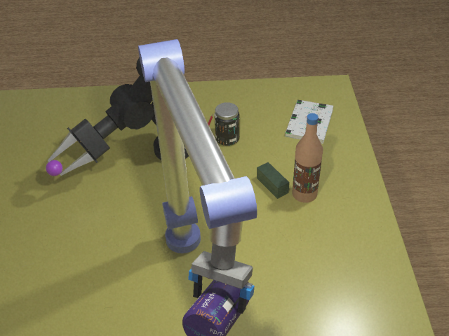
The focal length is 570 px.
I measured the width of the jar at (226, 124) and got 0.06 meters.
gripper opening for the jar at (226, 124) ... 0.06 meters
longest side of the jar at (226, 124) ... 0.11 meters
